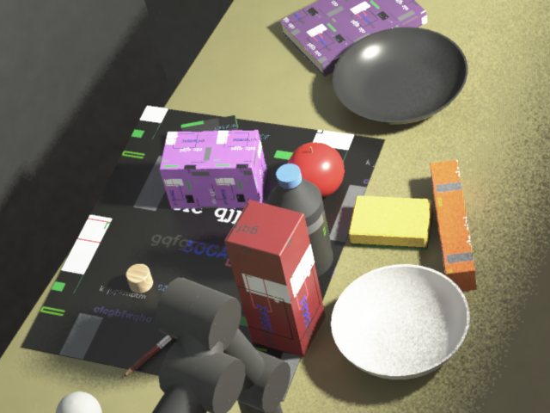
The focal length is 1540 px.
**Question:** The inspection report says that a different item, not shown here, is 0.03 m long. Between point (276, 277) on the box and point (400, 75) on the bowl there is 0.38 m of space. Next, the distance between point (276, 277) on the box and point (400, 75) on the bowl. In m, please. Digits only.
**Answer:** 0.38

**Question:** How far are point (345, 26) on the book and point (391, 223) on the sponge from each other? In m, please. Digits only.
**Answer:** 0.29

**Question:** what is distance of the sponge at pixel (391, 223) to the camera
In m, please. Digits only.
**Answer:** 1.46

